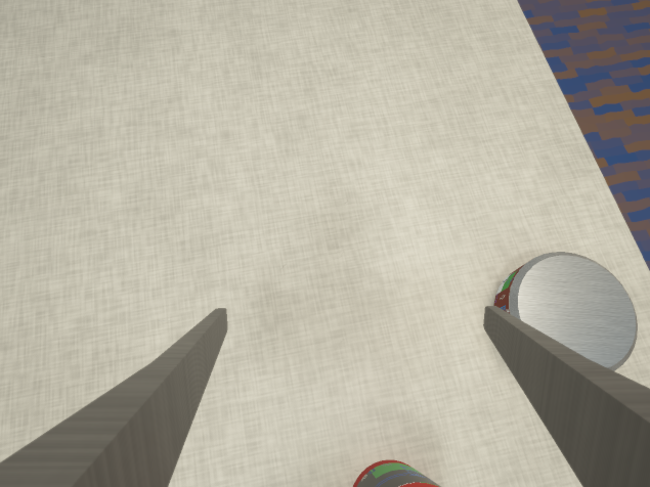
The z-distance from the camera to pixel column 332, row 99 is 376mm.
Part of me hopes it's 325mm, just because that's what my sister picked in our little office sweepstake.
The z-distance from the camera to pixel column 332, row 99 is 376mm.
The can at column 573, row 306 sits 278mm from the camera.
